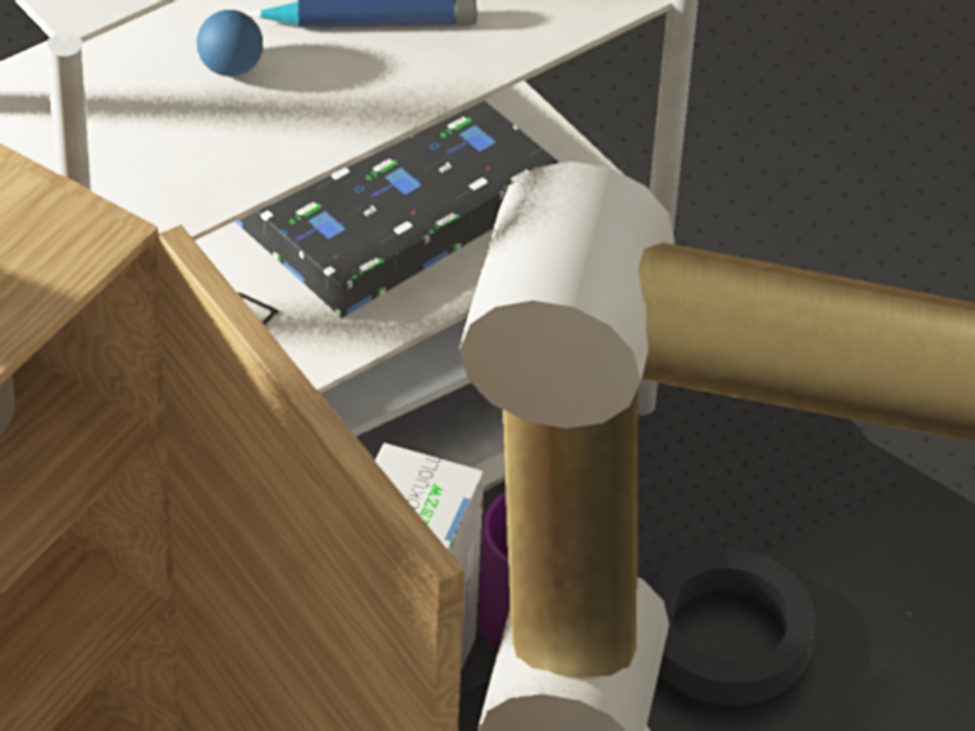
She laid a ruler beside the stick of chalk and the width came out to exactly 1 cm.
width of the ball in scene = 4 cm
